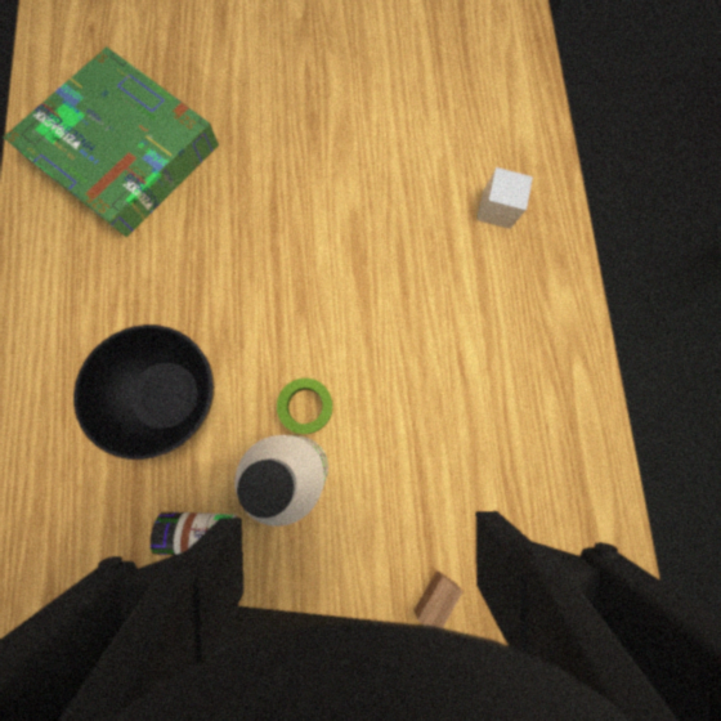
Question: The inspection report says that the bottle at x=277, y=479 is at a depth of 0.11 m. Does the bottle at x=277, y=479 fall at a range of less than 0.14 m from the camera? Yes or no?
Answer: Yes

